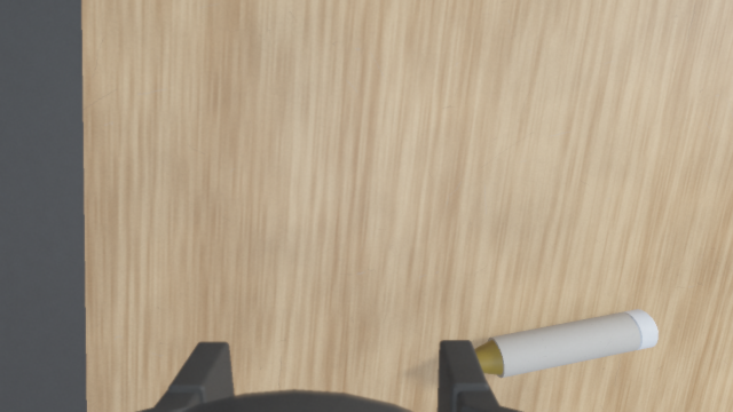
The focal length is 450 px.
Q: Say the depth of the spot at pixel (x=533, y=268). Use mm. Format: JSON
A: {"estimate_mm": 195}
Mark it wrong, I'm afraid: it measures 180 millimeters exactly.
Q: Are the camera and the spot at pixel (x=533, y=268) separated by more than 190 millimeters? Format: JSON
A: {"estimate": false}
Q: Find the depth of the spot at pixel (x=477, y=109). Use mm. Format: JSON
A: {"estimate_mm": 164}
